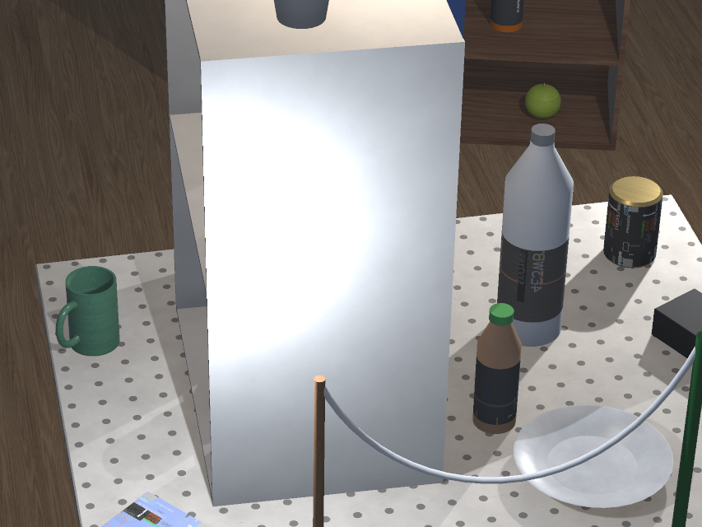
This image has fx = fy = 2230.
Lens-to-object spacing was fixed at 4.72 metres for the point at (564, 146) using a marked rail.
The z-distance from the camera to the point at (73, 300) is 2.89 metres.
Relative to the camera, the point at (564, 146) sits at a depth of 4.72 metres.
